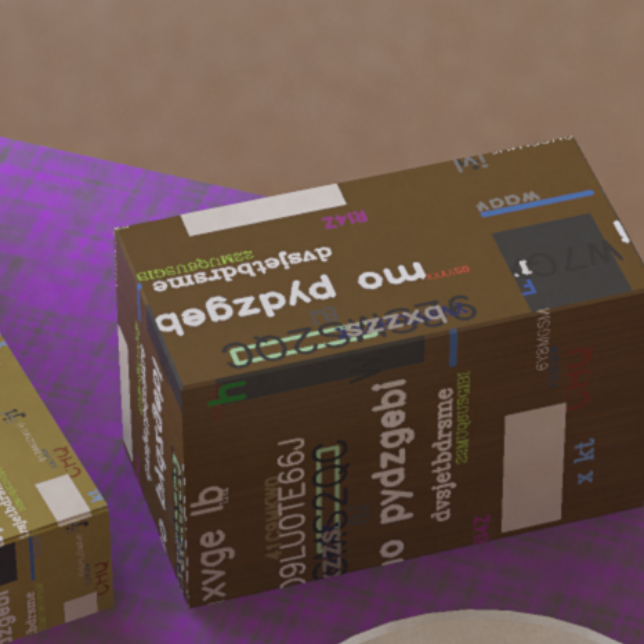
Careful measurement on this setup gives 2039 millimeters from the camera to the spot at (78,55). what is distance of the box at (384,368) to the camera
1451 millimeters.

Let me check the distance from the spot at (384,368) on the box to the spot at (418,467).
52 millimeters.

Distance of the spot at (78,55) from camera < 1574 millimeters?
Nope.

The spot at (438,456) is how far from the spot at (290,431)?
59 millimeters.

